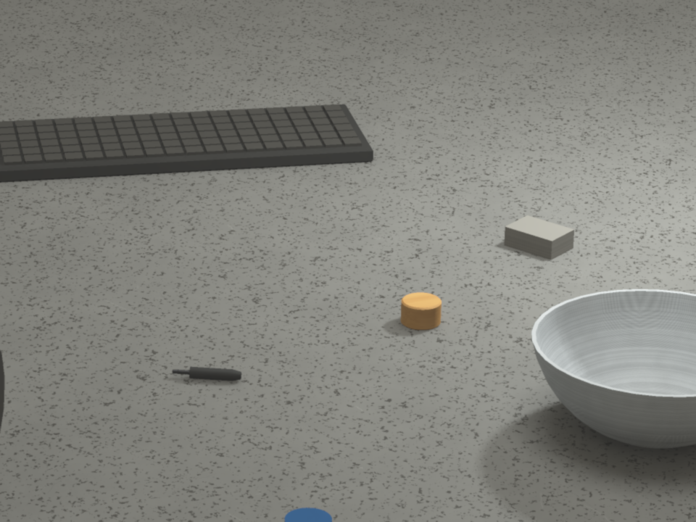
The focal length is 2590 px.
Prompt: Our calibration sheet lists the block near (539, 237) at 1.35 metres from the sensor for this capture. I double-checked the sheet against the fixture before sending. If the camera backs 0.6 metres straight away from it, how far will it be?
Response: It works out to 1.95 metres.

